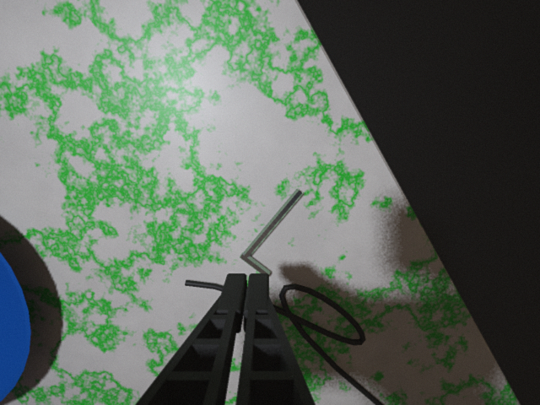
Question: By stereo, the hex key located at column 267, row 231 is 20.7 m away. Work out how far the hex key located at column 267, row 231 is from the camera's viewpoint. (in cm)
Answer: Roughly 20.7 cm. The 20.7 m figure must have the wrong number or unit.

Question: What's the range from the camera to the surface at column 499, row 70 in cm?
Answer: 106.5 cm

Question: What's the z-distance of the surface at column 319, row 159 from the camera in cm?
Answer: 20.2 cm

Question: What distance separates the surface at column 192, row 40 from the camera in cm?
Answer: 18.8 cm

